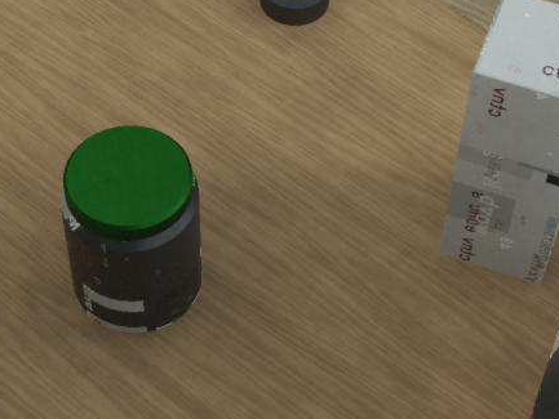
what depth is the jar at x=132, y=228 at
About 922 mm
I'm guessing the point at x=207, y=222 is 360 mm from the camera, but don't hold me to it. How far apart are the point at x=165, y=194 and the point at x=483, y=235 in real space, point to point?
About 217 mm
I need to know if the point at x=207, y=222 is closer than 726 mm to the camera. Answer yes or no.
No
